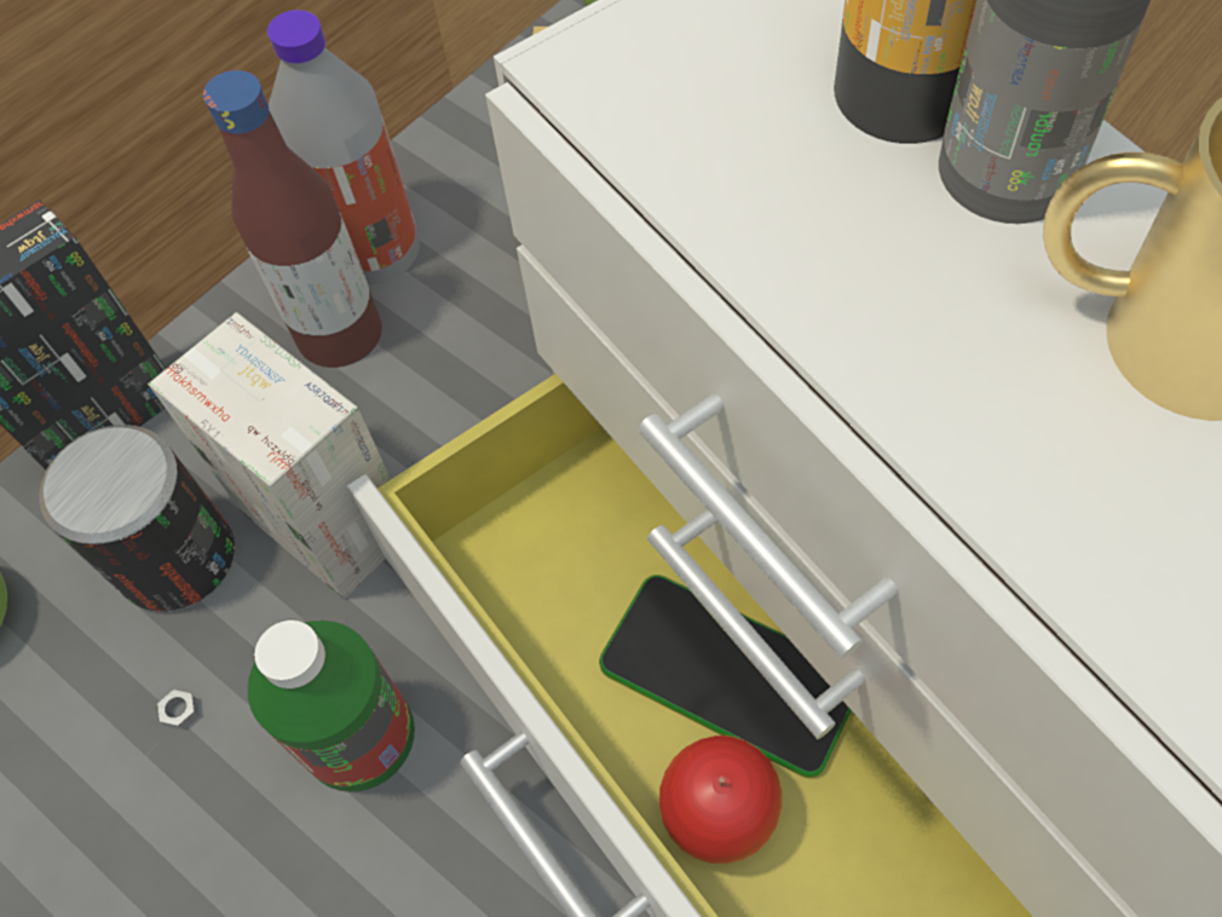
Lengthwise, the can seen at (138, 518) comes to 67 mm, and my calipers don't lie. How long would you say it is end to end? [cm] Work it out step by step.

Real span = 6.7 cm (your figure)
There's nothing to calculate: the length is 6.7 cm.
